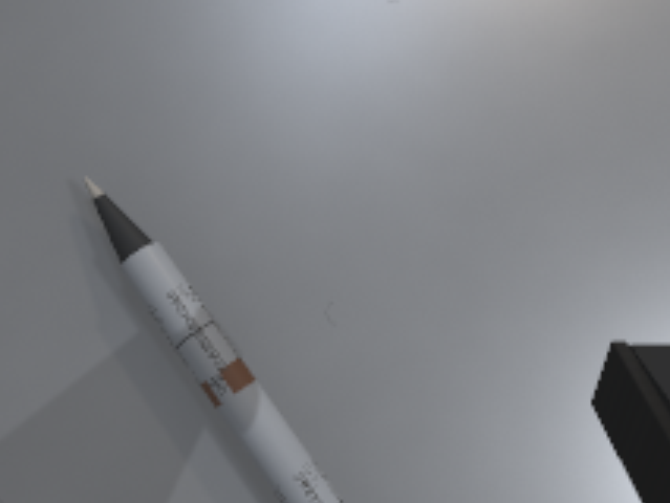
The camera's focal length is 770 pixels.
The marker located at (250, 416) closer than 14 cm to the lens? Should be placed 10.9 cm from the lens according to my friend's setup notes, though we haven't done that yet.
No.
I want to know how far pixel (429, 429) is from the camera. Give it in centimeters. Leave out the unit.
18.3
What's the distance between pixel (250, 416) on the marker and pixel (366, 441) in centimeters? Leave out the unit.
3
